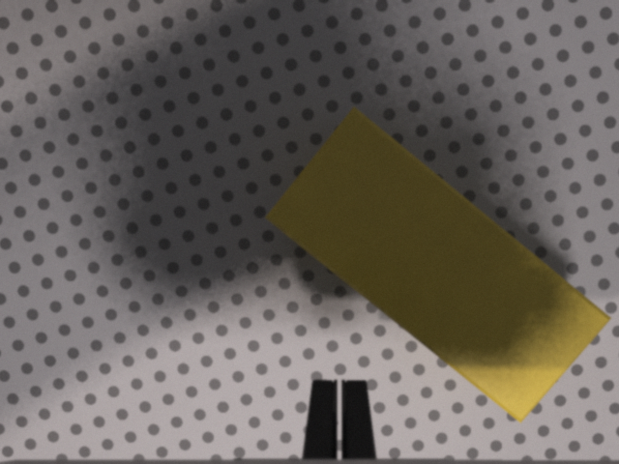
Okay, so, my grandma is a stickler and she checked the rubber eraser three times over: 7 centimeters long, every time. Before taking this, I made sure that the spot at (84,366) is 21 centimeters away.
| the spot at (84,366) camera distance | 21 centimeters. |
